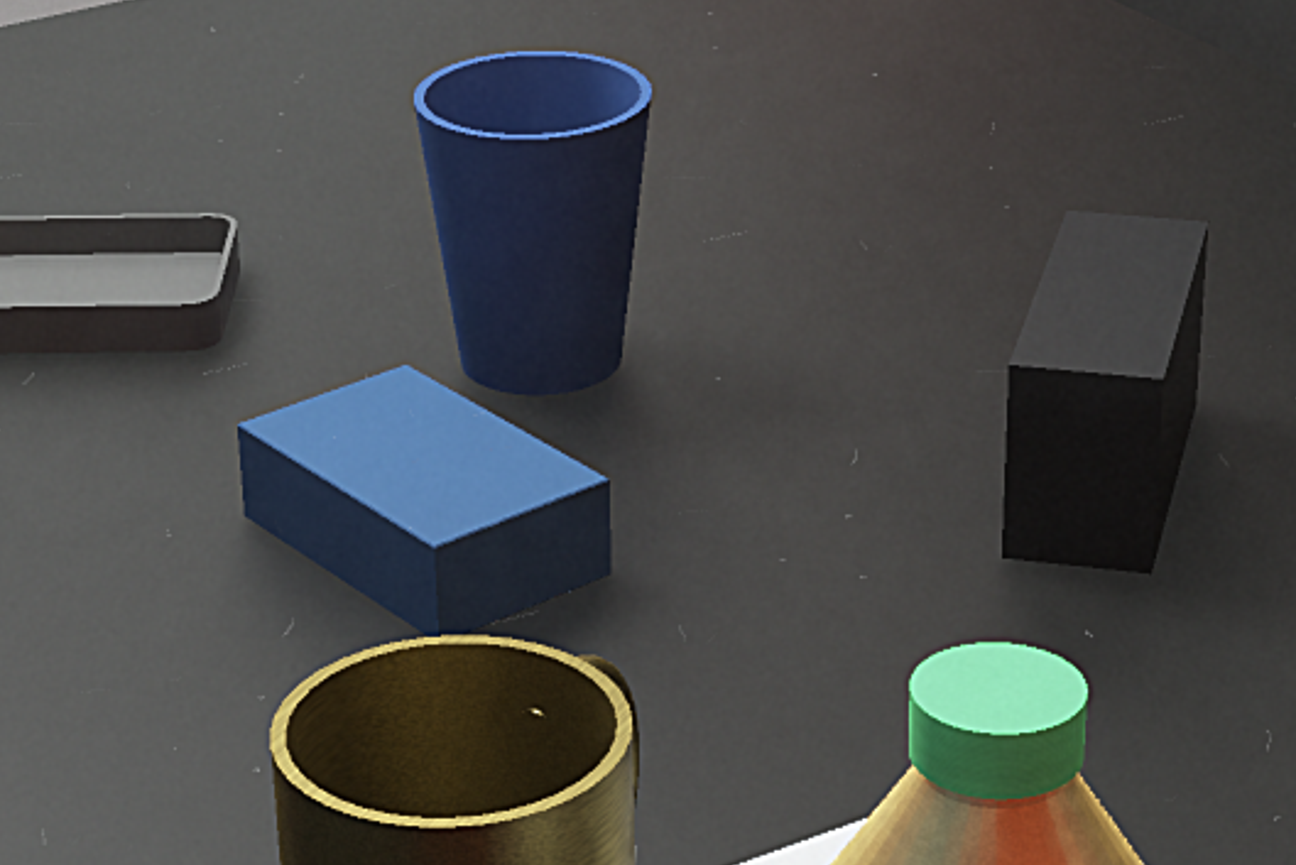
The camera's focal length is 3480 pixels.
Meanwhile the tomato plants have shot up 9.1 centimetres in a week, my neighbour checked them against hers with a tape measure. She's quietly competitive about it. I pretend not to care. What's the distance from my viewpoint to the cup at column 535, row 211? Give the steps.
Physical size ≈ 10.4 cm
Edge pixels: (532, 52), (532, 393)
Size in pixels = 393 - 52 = 341 px
Distance from the camera = focal length · physical size / size in pixels = 3480 · 10.4 / 341 = 106.1 cm
